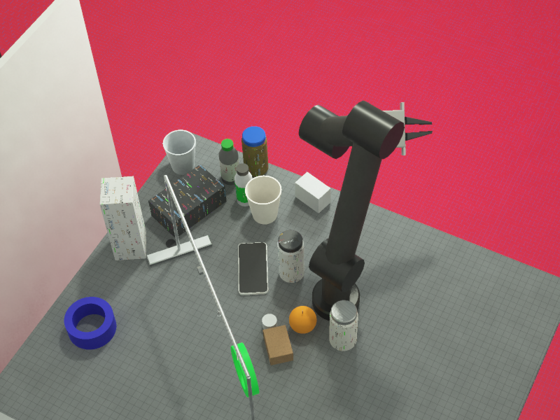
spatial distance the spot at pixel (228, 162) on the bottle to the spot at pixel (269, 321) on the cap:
0.44 m
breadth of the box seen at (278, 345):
0.05 m
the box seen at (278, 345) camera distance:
2.37 m
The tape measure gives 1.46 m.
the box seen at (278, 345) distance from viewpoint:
1.46 m
